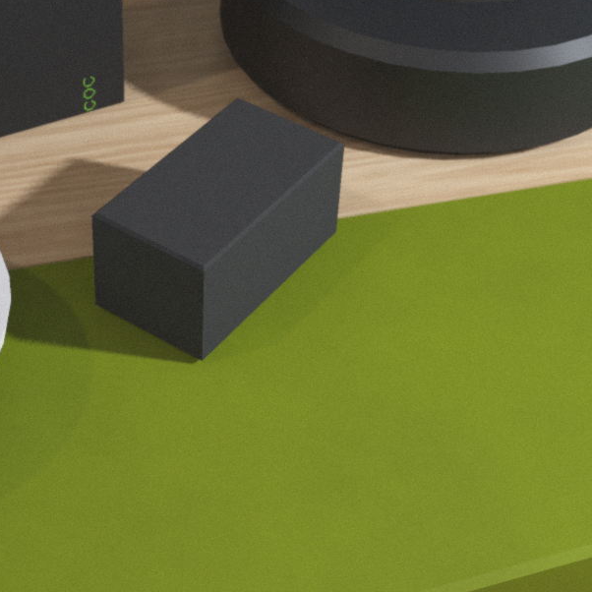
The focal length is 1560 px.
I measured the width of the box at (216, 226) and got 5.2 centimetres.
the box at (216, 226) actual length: 8.1 centimetres.
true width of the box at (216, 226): 5.2 centimetres.
